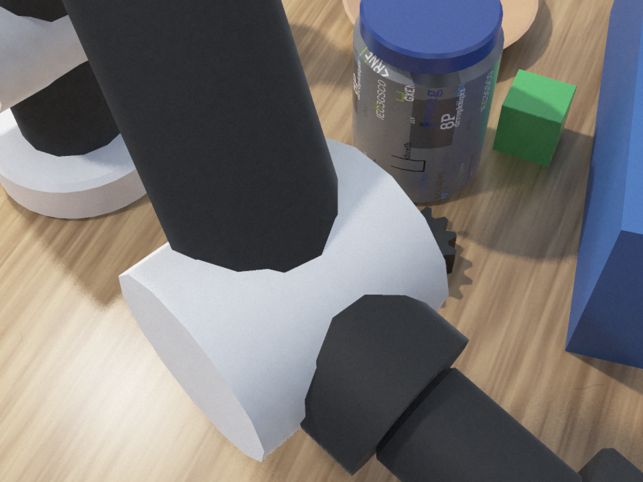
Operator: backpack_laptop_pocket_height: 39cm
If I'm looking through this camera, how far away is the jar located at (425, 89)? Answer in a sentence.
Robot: It's 46.1cm away.
